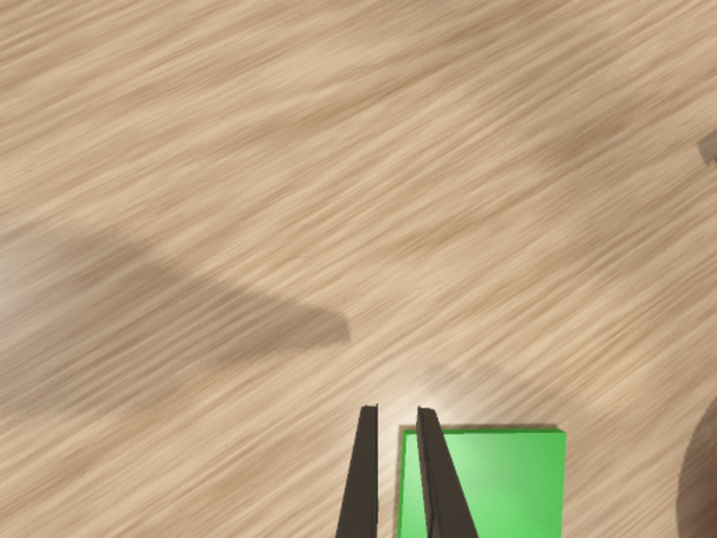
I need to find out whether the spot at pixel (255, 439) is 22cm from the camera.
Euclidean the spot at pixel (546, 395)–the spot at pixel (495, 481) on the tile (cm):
4.6
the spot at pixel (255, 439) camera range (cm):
17.9
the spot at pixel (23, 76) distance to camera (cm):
16.3
